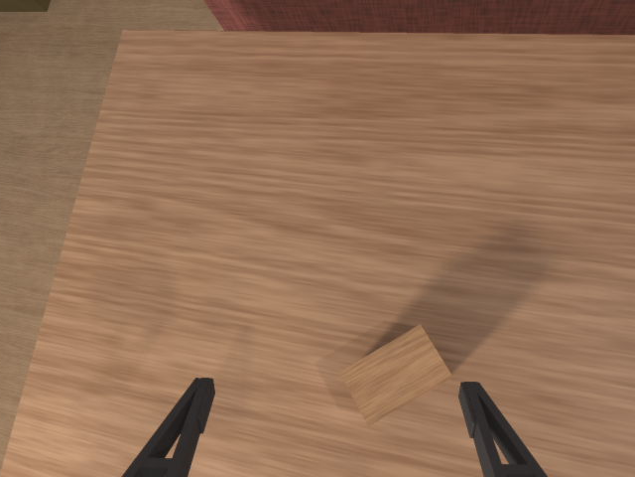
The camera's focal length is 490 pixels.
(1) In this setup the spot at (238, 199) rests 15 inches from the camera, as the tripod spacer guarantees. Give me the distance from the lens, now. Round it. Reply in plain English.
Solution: Along the camera's viewing axis, the spot at (238, 199) is 15 inches out.
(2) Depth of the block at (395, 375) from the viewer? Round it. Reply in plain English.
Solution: The z-distance from the camera to the block at (395, 375) is 11 inches.
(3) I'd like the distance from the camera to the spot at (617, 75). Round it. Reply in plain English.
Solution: The scene depth at the spot at (617, 75) is 13 inches.
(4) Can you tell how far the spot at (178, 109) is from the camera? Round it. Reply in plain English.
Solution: Measured from the camera, the spot at (178, 109) is 16 inches away.
